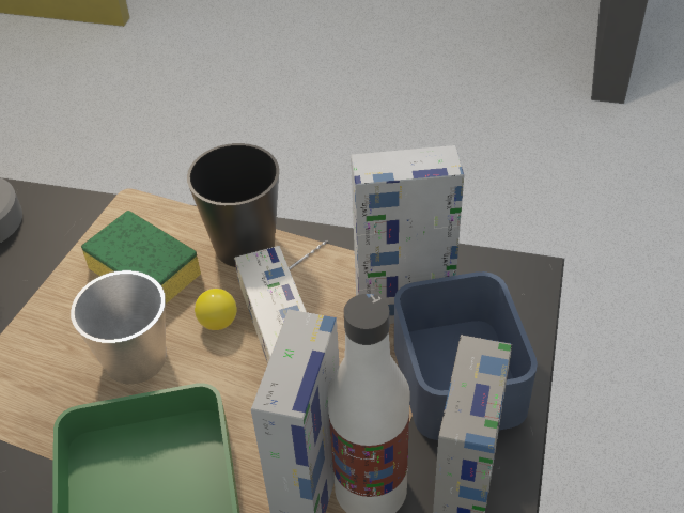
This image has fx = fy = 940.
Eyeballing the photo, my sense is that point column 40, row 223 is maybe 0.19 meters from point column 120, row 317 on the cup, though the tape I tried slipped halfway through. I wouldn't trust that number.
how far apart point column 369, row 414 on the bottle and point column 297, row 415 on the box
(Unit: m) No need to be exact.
Around 0.06 meters.

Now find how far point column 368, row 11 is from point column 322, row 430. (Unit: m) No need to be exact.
About 1.96 meters, straight-line.

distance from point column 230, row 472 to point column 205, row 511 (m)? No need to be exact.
approx 0.05 meters

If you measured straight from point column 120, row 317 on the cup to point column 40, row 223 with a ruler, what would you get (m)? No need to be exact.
Around 0.2 meters.

